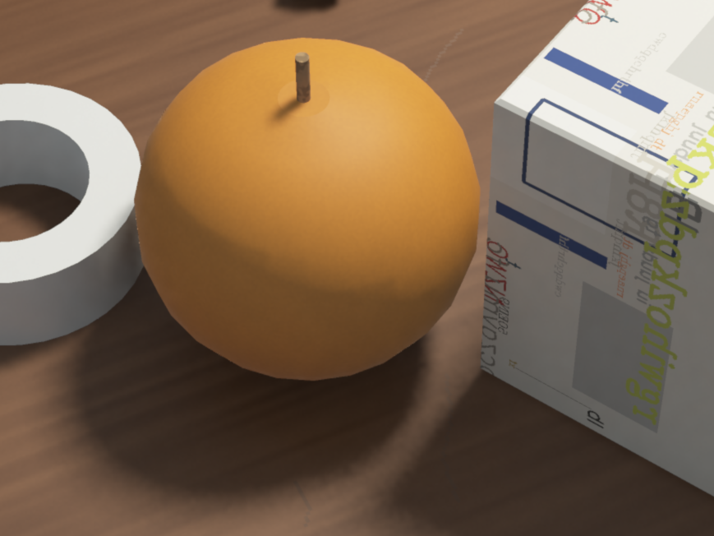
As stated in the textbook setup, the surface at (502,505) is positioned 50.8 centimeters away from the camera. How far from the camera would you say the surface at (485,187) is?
56.7 centimeters
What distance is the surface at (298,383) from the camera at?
53 centimeters
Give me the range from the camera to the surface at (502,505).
50.8 centimeters
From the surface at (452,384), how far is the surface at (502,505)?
3.5 centimeters
